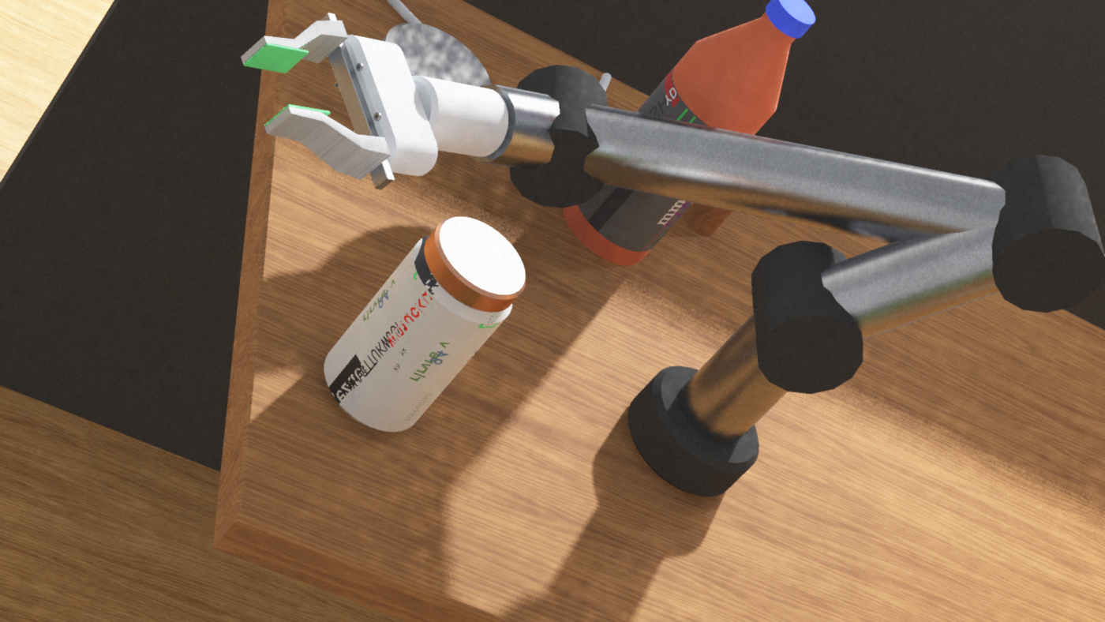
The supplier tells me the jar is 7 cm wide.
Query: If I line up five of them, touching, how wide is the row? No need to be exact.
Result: 35 cm
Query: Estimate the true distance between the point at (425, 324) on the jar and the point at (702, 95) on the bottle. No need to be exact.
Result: 35 cm
